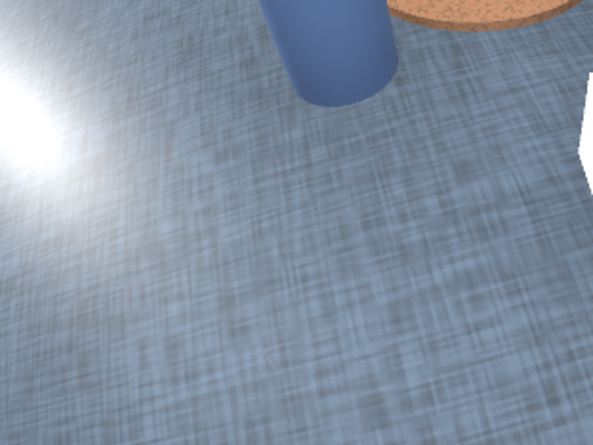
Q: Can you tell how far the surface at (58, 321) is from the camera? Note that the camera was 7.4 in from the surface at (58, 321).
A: 7.4 in.
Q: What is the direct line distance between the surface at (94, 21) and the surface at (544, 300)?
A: 9.9 in.
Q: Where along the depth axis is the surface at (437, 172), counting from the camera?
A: 6.8 in.
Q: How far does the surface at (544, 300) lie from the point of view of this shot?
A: 5.6 in.
